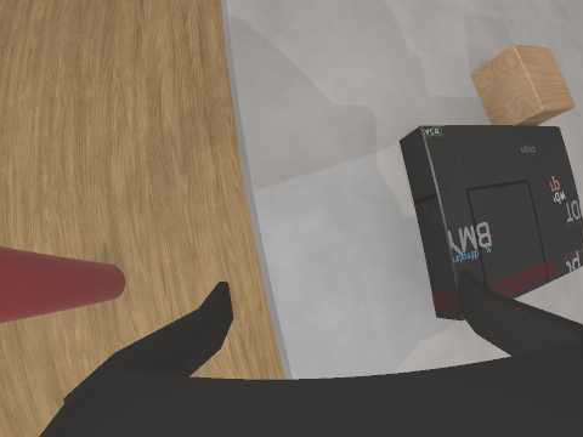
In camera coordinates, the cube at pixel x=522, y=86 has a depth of 0.177 m.
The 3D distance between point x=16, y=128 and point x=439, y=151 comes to 1.099 m.
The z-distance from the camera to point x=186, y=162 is 0.9 m.
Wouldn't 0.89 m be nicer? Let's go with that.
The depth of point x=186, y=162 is 0.9 m.
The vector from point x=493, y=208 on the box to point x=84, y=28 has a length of 1.197 m.
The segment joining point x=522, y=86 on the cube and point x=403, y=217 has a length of 0.115 m.
